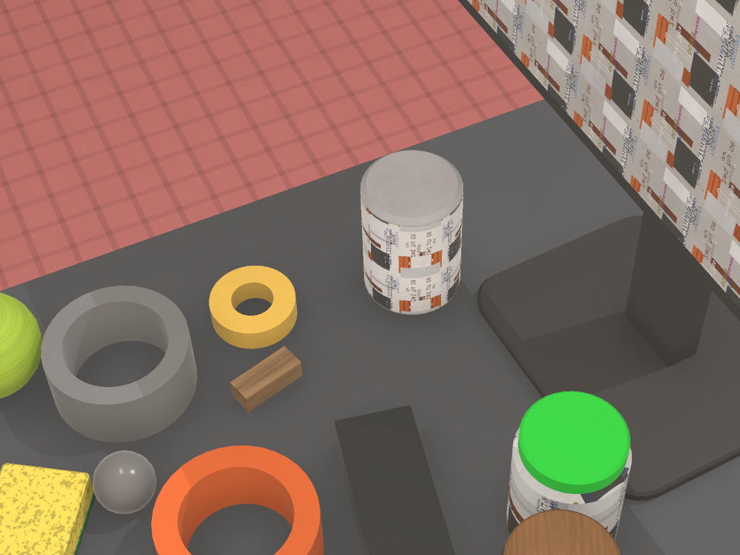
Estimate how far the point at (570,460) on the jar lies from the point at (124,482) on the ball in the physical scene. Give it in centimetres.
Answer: ~29.9 cm
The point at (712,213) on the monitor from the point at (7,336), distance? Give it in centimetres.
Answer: It's about 48.9 cm.
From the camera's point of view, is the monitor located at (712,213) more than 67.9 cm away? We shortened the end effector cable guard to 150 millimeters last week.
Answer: Yes
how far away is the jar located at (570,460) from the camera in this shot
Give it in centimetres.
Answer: Maybe 89.8 cm.
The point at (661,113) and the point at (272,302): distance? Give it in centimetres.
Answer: Roughly 33.8 cm.
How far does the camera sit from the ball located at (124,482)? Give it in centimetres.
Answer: The ball located at (124,482) sits about 97.9 cm away.
